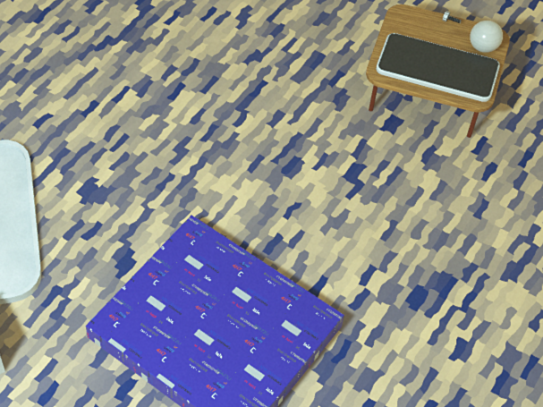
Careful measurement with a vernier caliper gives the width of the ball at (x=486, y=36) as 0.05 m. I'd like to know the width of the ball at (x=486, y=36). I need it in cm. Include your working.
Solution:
True size ≈ 5.0 cm (from the question)
So the width is 5.0 cm.
